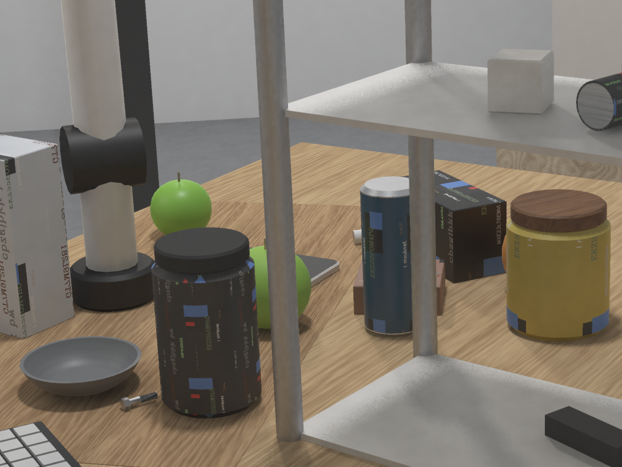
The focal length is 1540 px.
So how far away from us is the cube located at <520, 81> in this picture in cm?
Estimated at 103.7 cm.
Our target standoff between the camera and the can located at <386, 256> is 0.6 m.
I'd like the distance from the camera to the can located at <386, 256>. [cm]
I'd estimate 132.7 cm.
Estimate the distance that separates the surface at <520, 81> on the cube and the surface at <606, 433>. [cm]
Around 26.4 cm.
